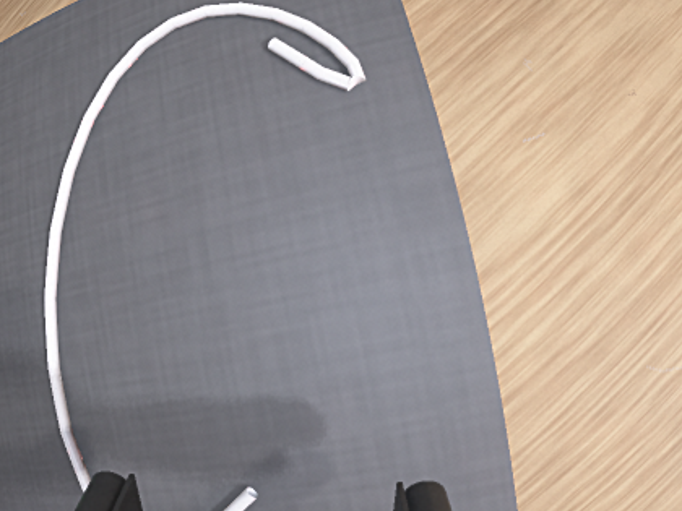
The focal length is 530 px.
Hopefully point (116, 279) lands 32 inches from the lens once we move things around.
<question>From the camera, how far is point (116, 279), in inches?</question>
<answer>8</answer>
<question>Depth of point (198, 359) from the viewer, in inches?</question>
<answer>7.6</answer>
